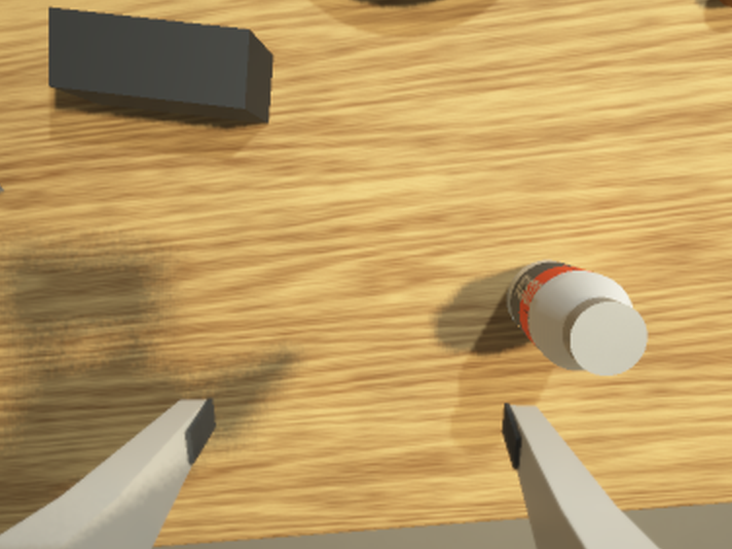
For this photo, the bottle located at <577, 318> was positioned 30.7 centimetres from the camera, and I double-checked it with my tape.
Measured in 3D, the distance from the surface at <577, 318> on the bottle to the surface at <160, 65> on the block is 31.9 centimetres.
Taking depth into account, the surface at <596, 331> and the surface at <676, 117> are 23.4 centimetres apart.
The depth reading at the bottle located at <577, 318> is 30.7 centimetres.
